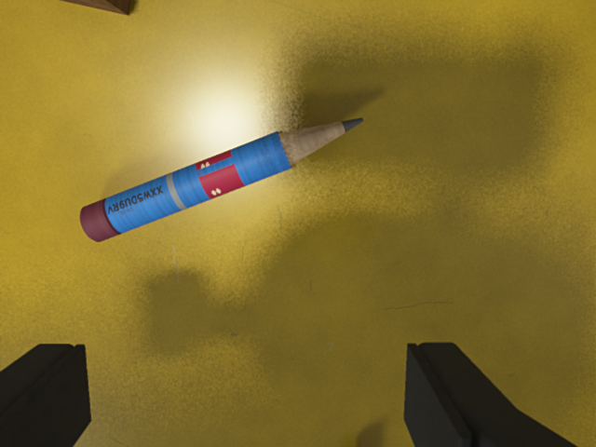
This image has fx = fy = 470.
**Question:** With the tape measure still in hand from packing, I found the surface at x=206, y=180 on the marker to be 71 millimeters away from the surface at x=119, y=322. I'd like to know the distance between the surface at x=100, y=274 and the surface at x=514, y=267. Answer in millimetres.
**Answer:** 160

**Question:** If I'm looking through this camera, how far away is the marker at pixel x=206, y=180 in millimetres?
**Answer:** 159

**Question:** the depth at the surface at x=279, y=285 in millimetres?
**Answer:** 182

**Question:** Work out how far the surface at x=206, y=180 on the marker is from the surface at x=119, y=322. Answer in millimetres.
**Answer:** 71

